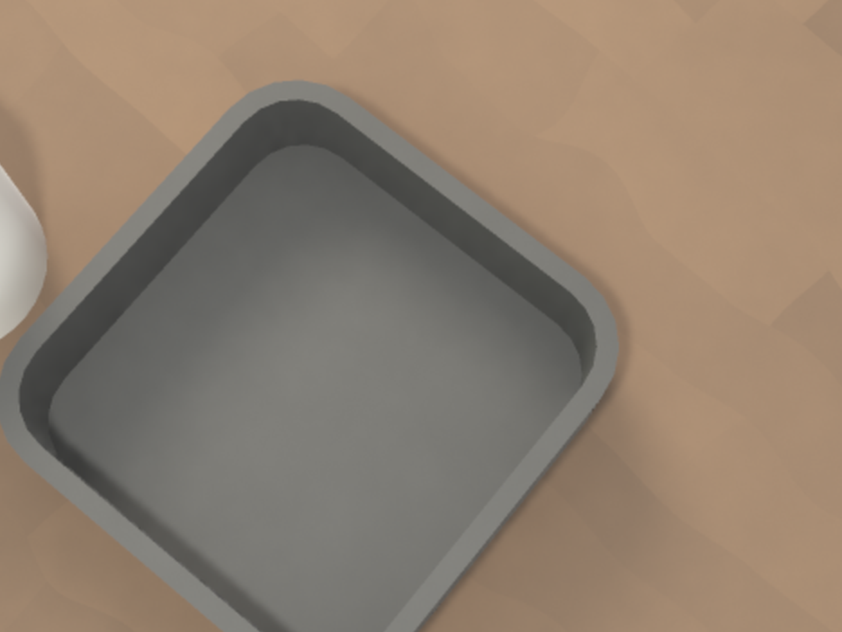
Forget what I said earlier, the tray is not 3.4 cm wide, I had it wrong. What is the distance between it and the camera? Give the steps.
Physical size ~ 15.7 cm
Edge pixels: (121, 228), (497, 530)
Size in pixels = sqrt((497 - 121)**2 + (530 - 228)**2) = 482 px
Focal length ~ 1450 px
Distance = focal length * physical size / size in pixels = 1450 * 15.7 / 482 = 47.2 cm
